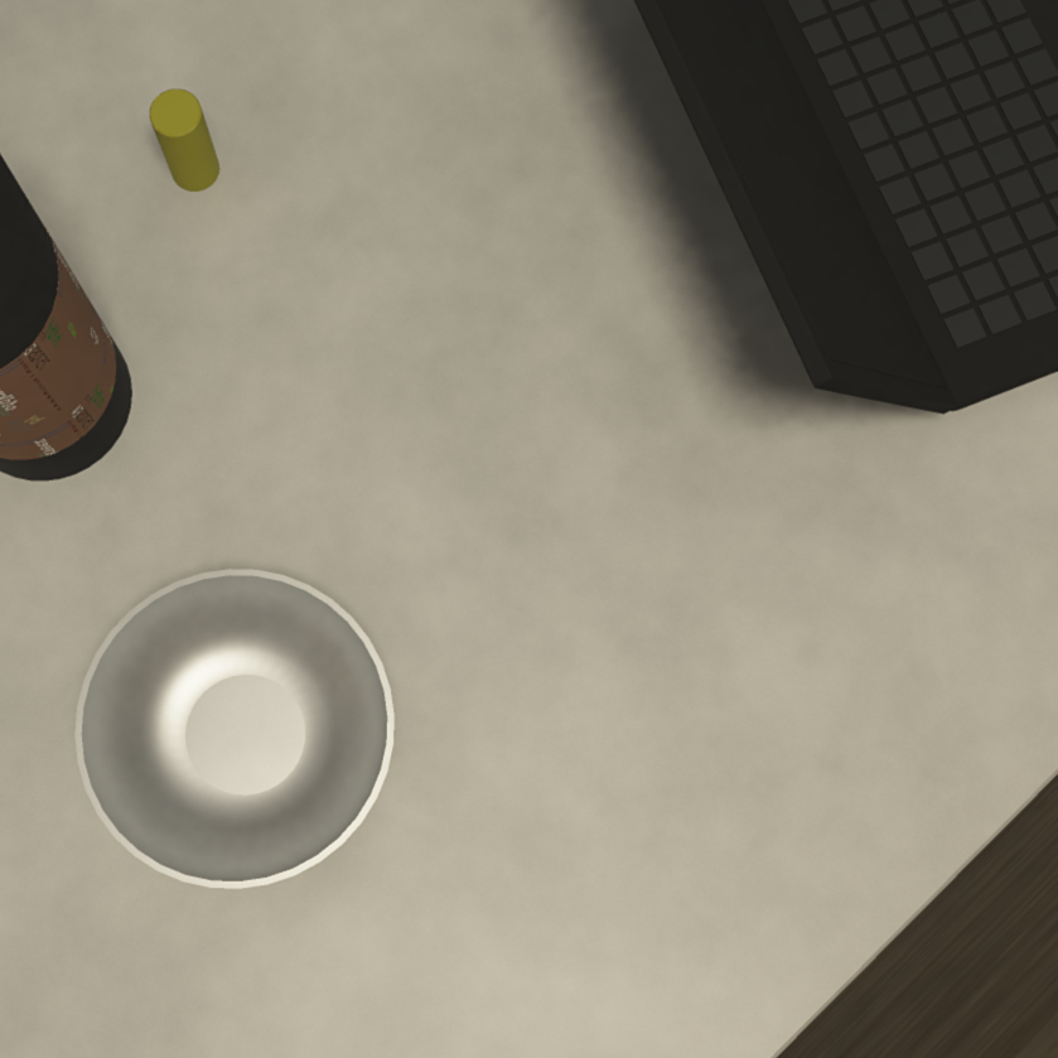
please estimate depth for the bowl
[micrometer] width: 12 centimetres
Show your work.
Actual span ≈ 12.0 cm (from the question)
Opposite edges: (121, 842), (348, 614)
Apparent span = sqrt((348 - 121)^2 + (842 - 614)^2) = 322 px
Focal length ≈ 1630 px
Distance from the camera = focal length * actual span / apparent span = 1630 * 12.0 / 322 = 60.7 cm
